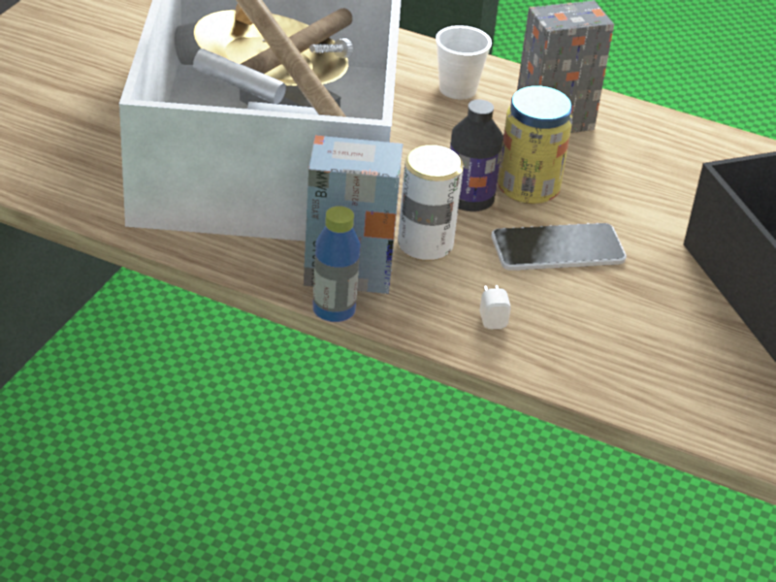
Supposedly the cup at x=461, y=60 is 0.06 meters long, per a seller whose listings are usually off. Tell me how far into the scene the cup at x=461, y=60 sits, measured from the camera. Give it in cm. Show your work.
Actual size: about 9.7 cm
Edge pixels: (463, 26), (463, 98)
Size in pixels = 98 - 26 = 72 px
Focal length: about 1550 px
Distance = focal length * actual size / size in pixels = 1550 * 9.7 / 72 = 208.8 cm
